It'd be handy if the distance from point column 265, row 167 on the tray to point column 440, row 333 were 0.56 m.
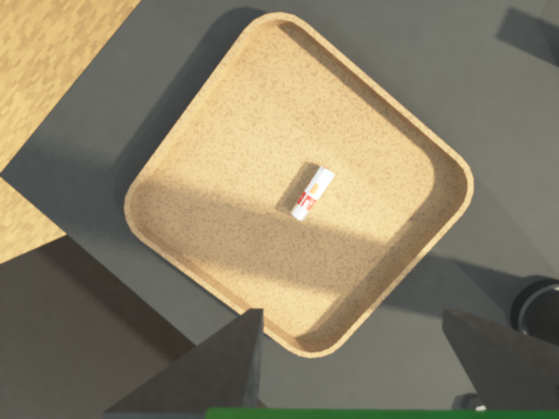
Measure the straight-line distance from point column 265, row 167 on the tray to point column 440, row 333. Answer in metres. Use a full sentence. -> The Euclidean distance from point column 265, row 167 on the tray to point column 440, row 333 measures 0.305 m.
